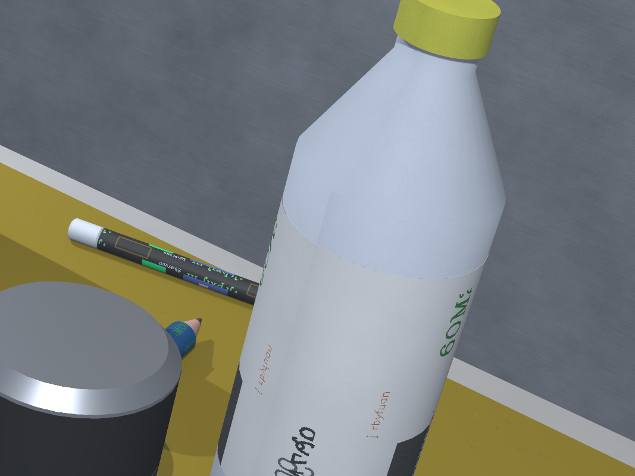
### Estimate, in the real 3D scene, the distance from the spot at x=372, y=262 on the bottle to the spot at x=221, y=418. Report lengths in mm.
Roughly 141 millimeters.

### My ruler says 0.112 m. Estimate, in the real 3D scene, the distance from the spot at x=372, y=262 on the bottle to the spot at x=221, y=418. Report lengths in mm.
I get 112 millimeters.

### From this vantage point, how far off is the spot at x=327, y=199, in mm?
The camera is 361 millimeters from the spot at x=327, y=199.

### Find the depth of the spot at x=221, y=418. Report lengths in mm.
That's 453 millimeters.

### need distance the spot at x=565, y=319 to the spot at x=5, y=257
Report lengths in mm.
It comes to 378 millimeters.

